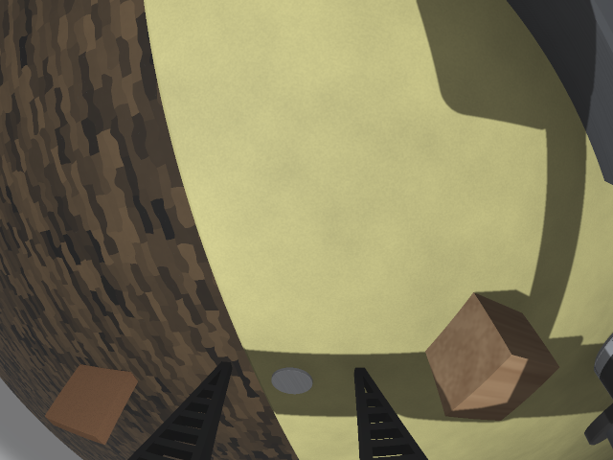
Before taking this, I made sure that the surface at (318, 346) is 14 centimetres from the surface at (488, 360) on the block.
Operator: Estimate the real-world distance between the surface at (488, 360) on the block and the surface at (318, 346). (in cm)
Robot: 14 cm
